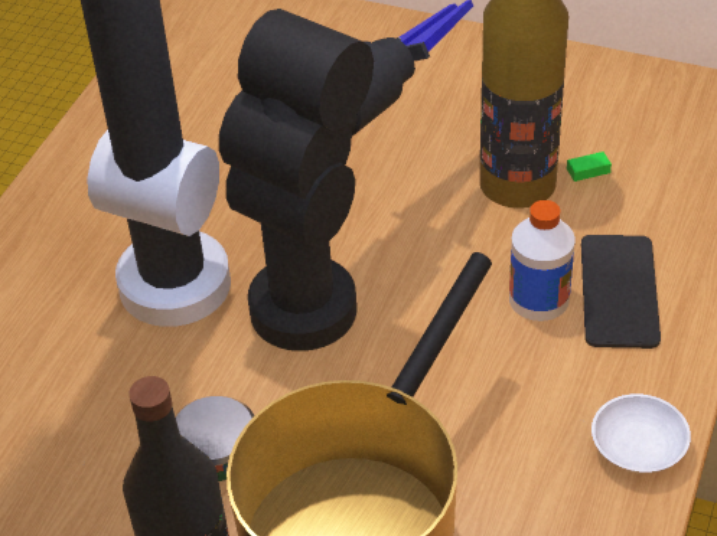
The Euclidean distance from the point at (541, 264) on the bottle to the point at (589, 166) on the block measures 0.8 ft.
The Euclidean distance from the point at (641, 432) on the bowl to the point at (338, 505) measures 1 ft.
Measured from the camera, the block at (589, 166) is 5.5 ft away.
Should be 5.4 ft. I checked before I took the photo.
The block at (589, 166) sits 5.4 ft from the camera.
